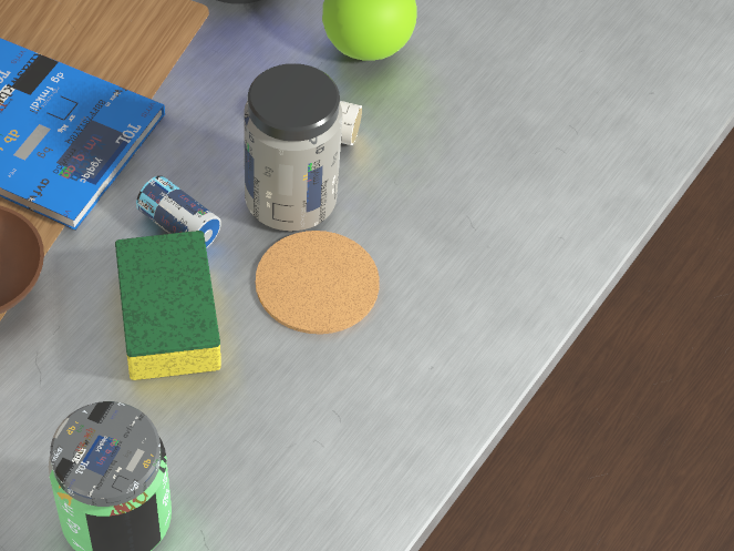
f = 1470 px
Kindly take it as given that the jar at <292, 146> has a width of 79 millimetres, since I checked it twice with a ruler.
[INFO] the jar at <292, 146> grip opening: 79 millimetres
